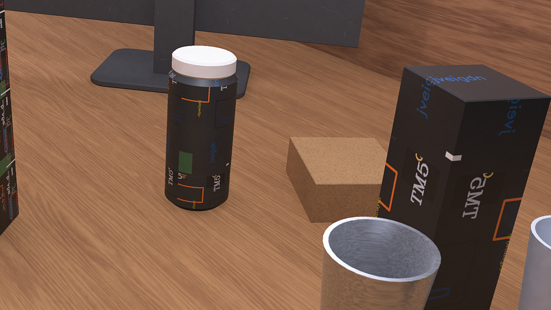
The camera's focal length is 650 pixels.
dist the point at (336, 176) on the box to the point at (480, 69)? 8 inches
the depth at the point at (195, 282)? 20.4 inches
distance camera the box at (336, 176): 24.5 inches
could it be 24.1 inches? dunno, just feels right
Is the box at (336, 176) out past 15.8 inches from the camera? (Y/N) Y
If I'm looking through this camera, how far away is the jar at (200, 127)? 22.8 inches
